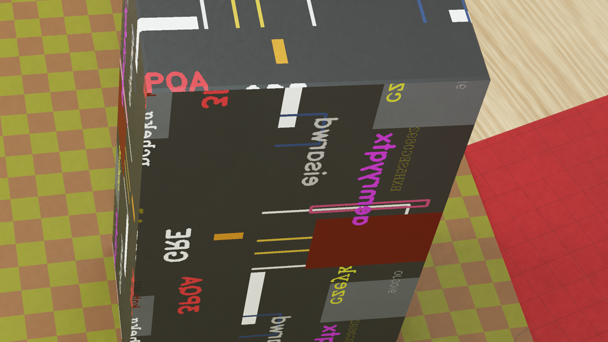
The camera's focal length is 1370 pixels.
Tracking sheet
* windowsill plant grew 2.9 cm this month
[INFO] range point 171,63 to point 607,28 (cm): 136
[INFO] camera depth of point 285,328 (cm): 47.9
